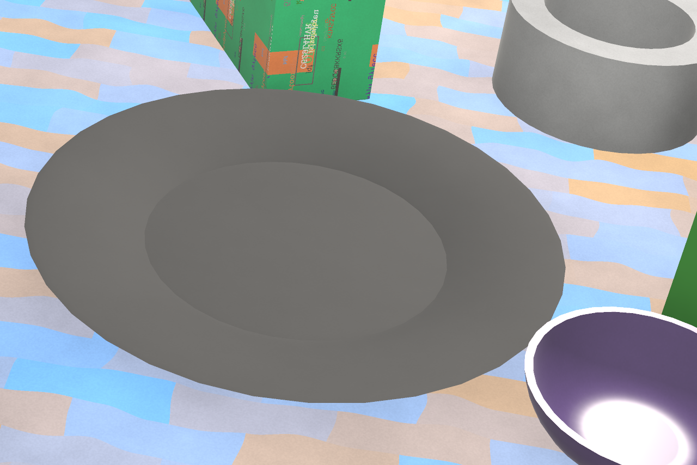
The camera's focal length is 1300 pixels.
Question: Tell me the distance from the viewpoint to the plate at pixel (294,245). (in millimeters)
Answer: 523 millimeters.

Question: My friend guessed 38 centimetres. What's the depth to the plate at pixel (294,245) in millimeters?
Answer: 523 millimeters.

